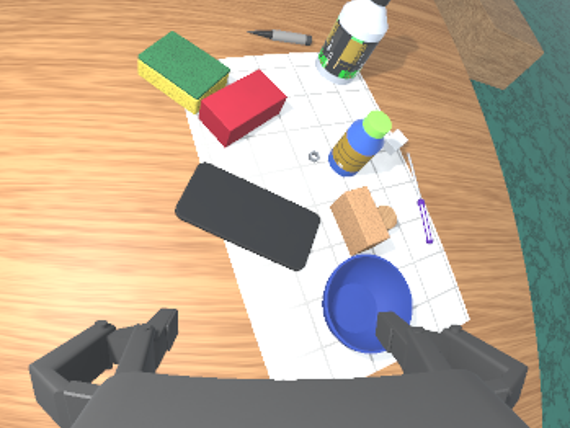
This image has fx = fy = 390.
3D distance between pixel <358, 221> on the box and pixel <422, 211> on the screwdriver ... 13.1 cm.
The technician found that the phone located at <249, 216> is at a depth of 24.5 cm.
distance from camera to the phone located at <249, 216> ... 24.5 cm.
